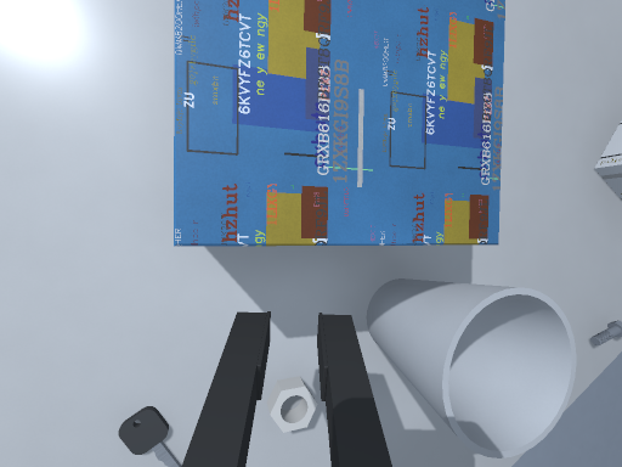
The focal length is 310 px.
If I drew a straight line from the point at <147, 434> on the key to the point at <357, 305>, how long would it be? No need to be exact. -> 0.14 m.
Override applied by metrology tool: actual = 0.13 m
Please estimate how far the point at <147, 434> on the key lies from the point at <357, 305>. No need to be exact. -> 0.13 m.
